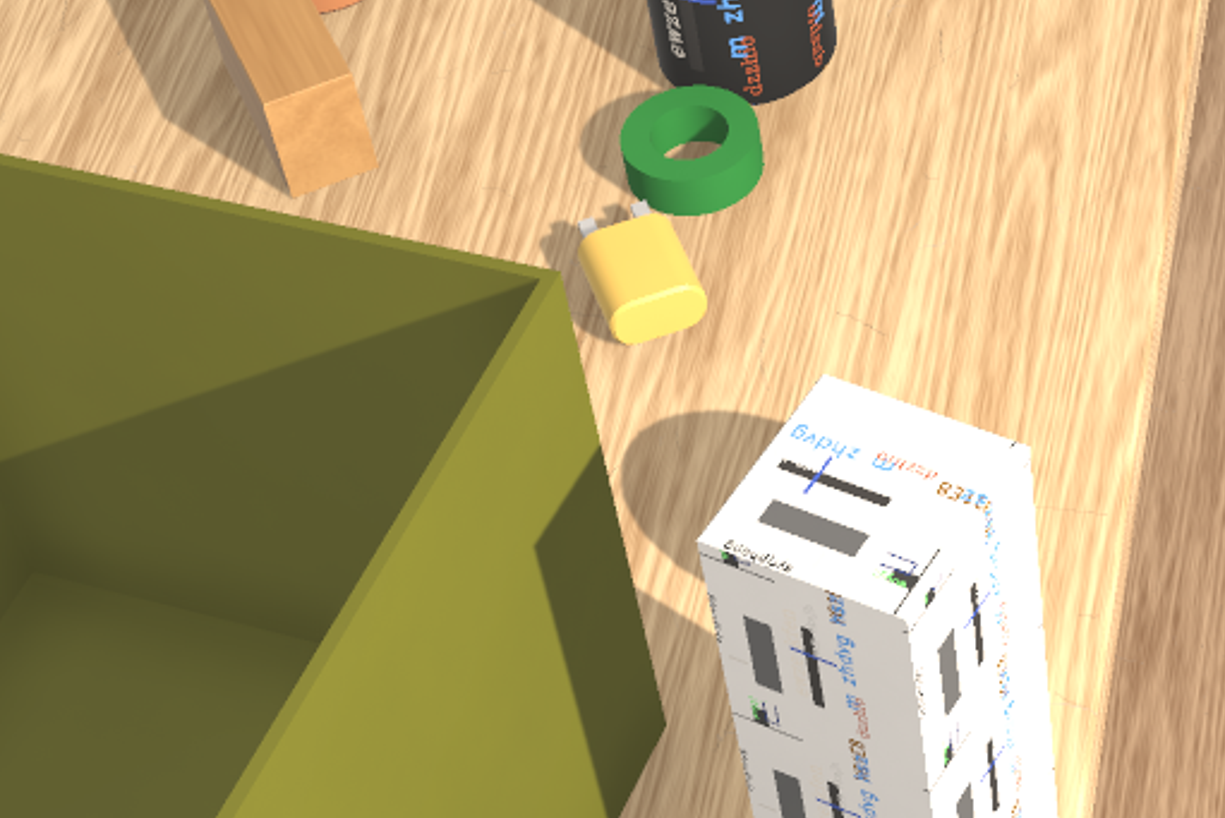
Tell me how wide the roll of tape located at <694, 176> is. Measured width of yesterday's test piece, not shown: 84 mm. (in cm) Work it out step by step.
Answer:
Depth: about 126.8 cm
Edge pixels: (622, 151), (761, 151)
Span in pixels = 761 - 622 = 139 px
Focal length: about 3180 px
True span = depth * span in pixels / focal length = 126.8 * 139 / 3180 = 5.5 cm
